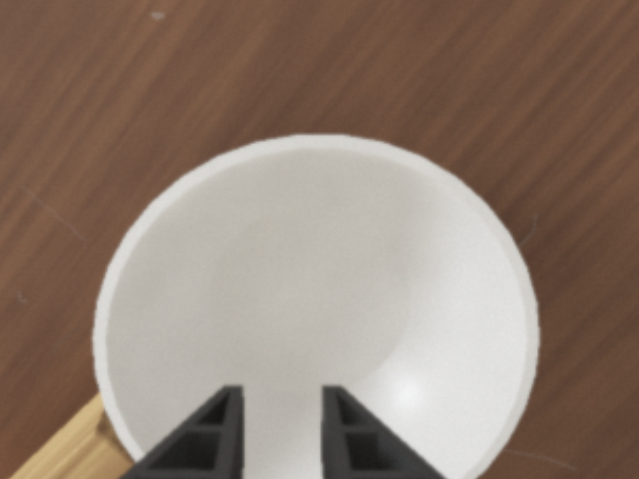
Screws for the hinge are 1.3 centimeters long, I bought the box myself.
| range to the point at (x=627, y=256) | 25 centimeters. |
